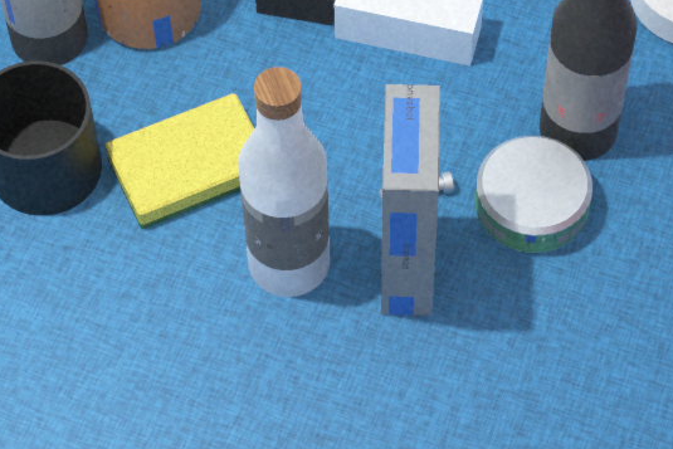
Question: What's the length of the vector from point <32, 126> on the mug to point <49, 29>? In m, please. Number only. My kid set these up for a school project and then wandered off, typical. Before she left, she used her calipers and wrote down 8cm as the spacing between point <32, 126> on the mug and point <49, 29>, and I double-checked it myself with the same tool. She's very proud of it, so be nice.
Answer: 0.08

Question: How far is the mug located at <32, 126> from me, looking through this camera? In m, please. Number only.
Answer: 1.73

